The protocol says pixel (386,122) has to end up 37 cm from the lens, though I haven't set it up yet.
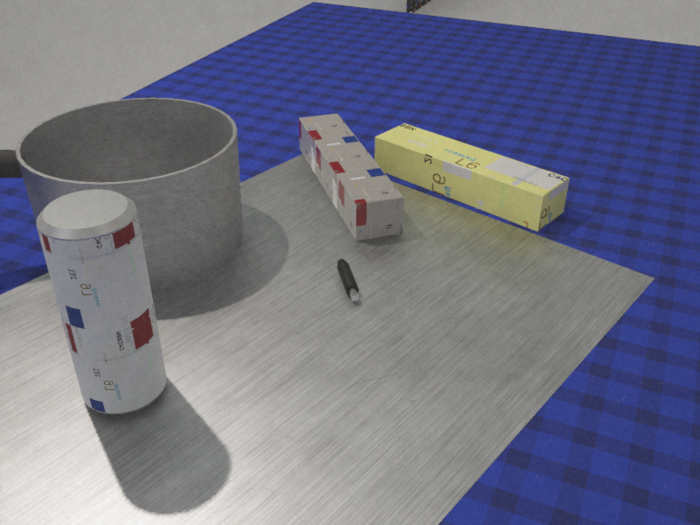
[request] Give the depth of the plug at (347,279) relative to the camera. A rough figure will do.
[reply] 56 cm.
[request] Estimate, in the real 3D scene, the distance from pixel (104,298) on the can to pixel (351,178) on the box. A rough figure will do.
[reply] 30 cm.
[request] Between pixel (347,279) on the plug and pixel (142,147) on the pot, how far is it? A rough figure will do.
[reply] 25 cm.
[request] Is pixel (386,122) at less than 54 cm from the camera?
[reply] No.
